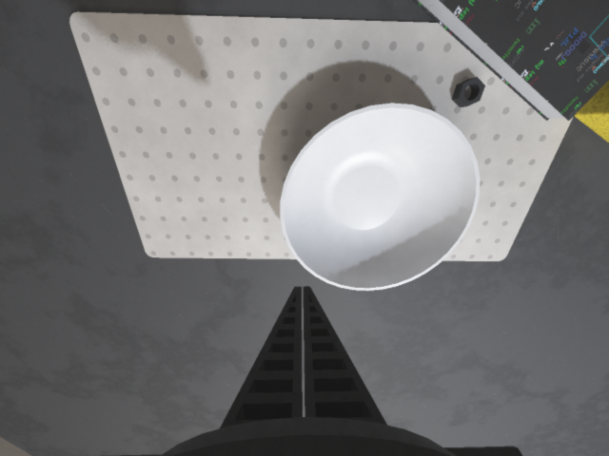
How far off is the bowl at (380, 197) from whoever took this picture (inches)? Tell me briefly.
Somewhere near 9.3 in.

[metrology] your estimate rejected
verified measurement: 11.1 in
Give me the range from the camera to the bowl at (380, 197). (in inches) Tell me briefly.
11.1 in, going by the figure you gave.

